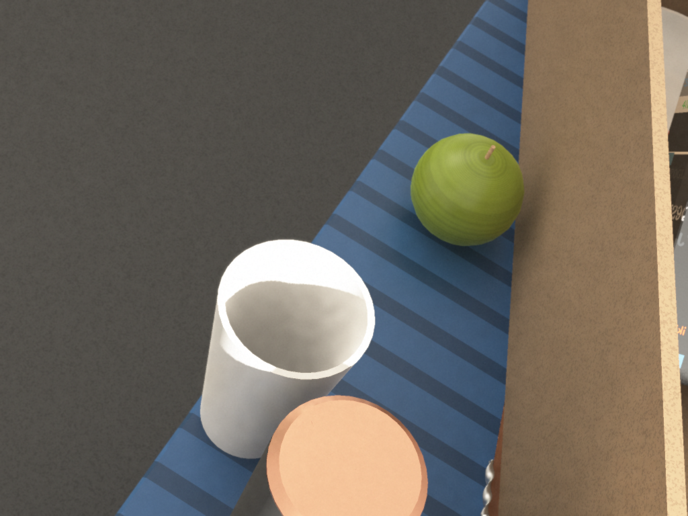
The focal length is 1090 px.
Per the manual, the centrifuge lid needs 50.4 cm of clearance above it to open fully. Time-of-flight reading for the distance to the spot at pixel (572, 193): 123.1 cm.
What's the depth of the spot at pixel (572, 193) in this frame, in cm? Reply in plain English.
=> The range from the camera to the spot at pixel (572, 193) is 123.1 cm.
